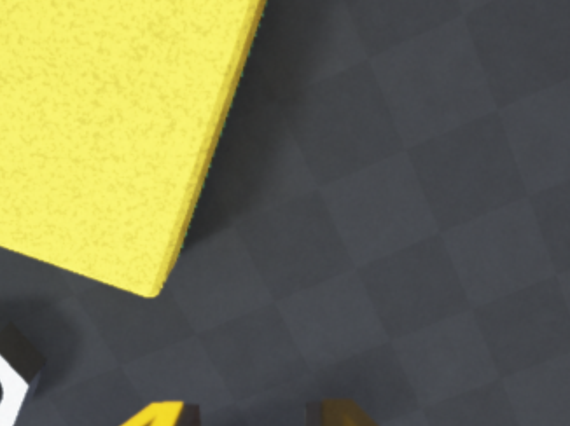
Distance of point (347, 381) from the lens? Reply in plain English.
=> Point (347, 381) is at a depth of 238 millimeters.
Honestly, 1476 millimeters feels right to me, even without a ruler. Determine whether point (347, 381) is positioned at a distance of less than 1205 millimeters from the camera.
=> Yes.
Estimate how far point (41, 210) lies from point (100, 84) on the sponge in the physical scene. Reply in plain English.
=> In the real scene, point (100, 84) on the sponge and point (41, 210) are separated by 39 millimeters, point to point.
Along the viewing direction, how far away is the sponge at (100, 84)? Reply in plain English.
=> The camera depth at the sponge at (100, 84) is 179 millimeters.
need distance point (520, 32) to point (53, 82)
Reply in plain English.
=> Straight-line distance, point (520, 32) to point (53, 82): 131 millimeters.
